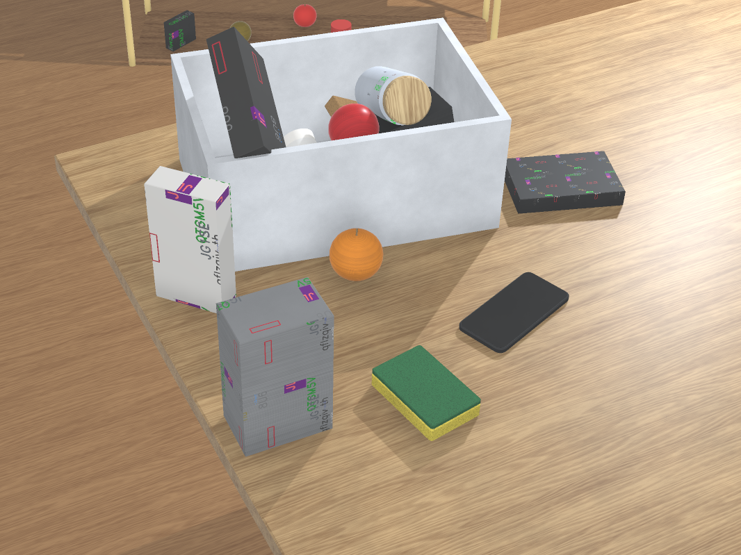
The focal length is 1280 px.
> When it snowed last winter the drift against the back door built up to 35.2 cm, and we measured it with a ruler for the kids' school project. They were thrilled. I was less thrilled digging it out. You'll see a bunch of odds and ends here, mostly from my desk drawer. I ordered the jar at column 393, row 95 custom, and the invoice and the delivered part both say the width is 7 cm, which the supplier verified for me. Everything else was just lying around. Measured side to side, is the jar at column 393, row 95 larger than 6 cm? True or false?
True
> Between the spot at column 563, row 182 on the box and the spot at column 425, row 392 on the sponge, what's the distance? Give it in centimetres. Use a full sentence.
Measured in 3D, the distance from the spot at column 563, row 182 on the box to the spot at column 425, row 392 on the sponge is 51 cm.
